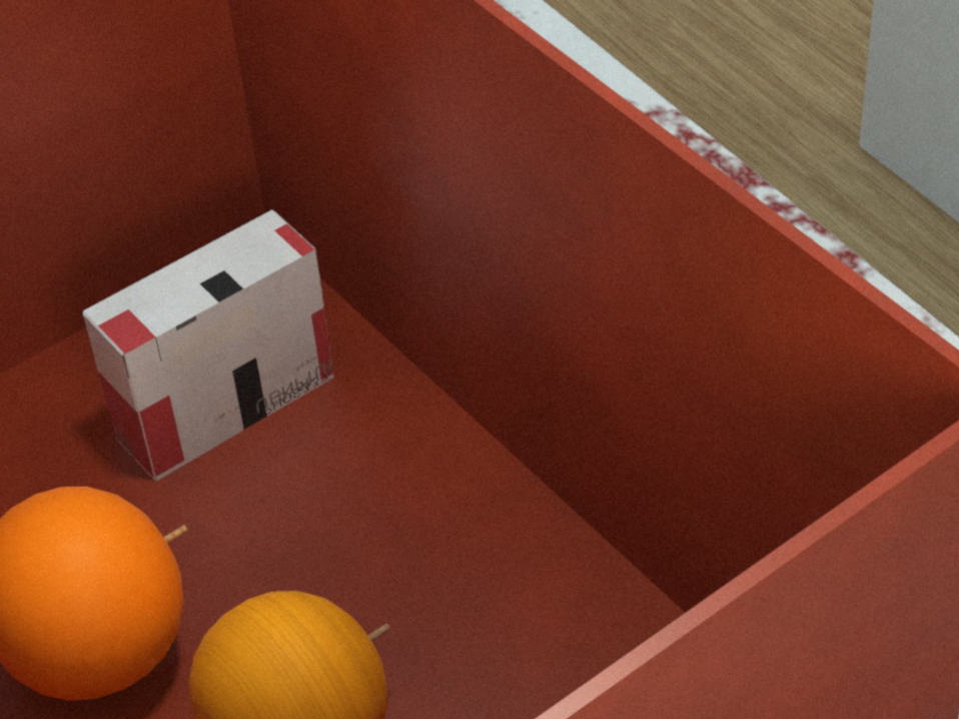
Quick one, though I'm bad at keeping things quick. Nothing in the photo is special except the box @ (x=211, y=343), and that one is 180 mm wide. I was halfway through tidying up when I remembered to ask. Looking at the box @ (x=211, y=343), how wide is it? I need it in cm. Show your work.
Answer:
Real size: about 18.0 cm (as stated)
There's nothing to calculate: the width is 18.0 cm.
